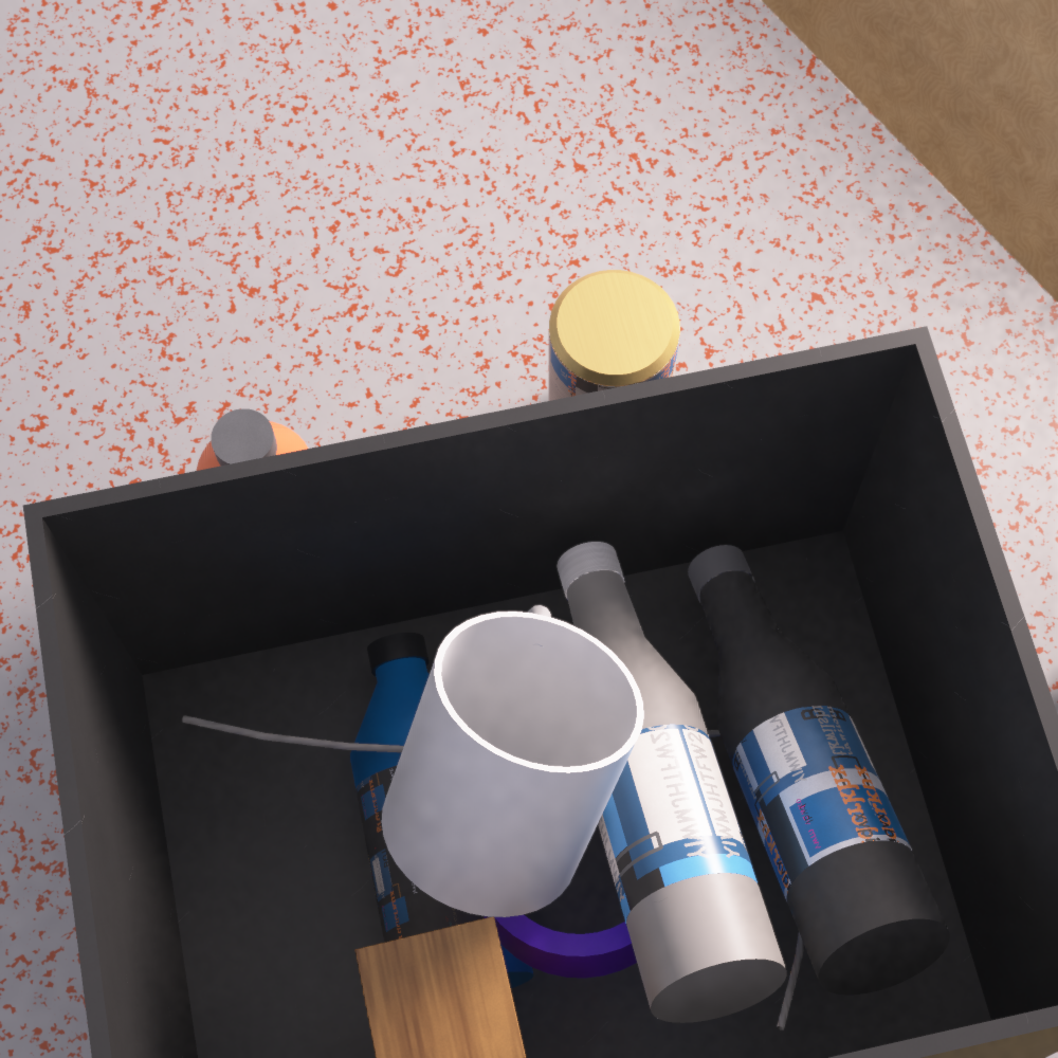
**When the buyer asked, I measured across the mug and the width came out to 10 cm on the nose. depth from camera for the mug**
87.7 cm.

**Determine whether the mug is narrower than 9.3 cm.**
No.

